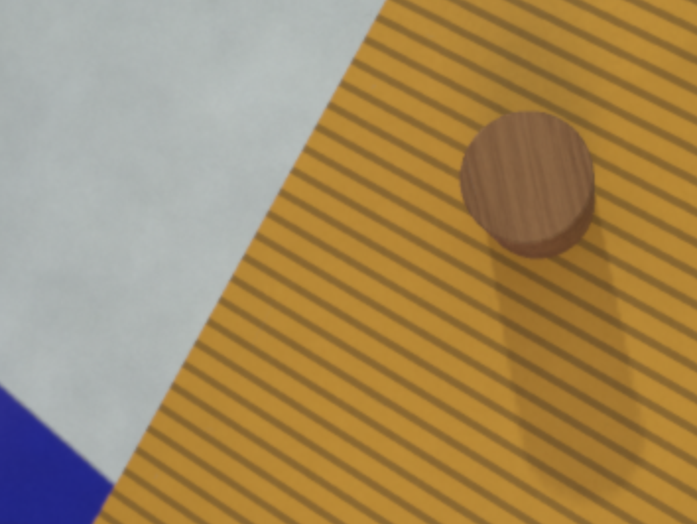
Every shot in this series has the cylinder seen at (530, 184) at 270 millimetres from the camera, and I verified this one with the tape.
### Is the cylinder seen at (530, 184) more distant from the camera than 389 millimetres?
No.

